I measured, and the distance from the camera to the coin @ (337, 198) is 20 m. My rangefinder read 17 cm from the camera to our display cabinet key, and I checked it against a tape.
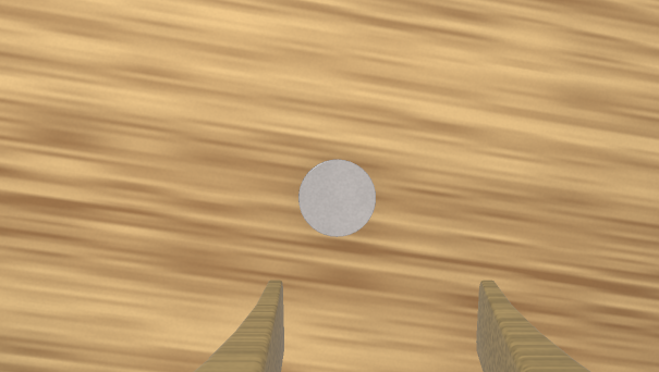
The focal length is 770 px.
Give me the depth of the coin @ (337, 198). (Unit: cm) I think there's been a mix-up: it looks like 20.5 cm, not 20 m.
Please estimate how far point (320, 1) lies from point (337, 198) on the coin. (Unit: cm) approximately 5.2 cm
